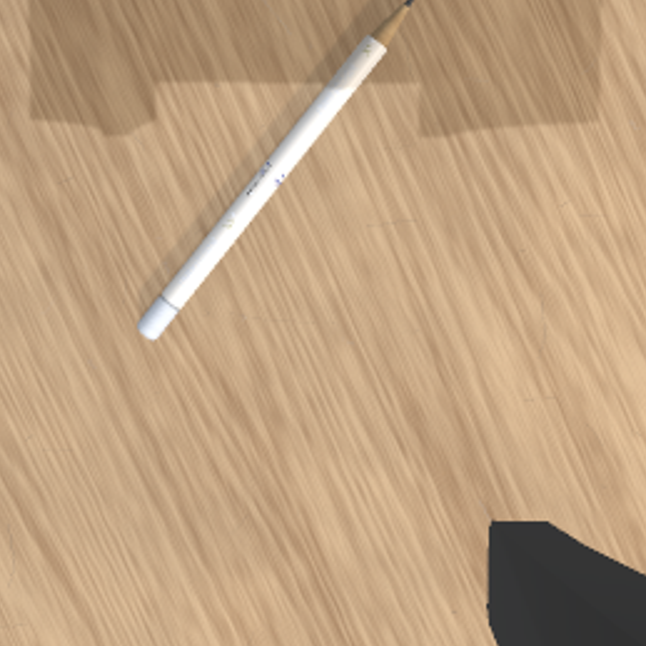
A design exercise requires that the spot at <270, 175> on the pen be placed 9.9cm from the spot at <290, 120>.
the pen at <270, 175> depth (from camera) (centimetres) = 37.9
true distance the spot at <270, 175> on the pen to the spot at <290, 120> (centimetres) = 2
